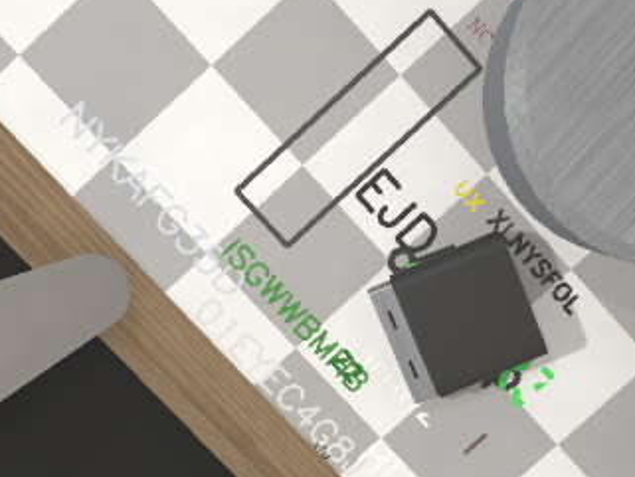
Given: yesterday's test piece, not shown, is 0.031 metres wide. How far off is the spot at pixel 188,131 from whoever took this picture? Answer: 0.223 metres.
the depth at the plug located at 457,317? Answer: About 0.215 metres from the camera.
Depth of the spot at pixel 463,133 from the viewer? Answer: I'd estimate 0.222 metres.
